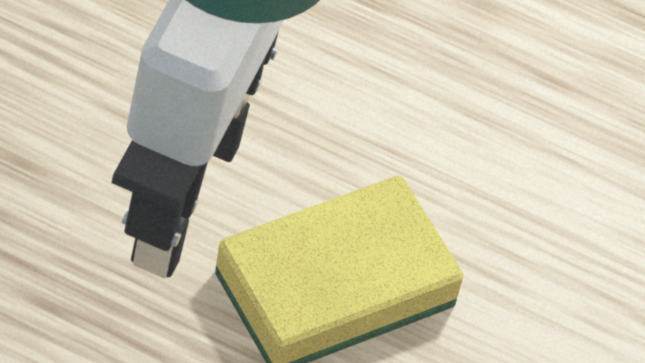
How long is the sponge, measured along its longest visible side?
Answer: 0.3 feet
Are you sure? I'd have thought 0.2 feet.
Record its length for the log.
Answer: 0.3 feet
